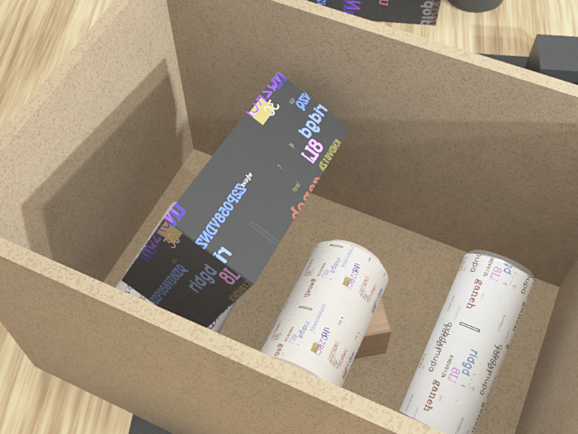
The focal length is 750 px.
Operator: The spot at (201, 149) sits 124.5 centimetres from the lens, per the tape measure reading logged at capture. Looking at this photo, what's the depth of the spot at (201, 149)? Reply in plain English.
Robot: The distance between the lens and the spot at (201, 149) is 124.5 centimetres.
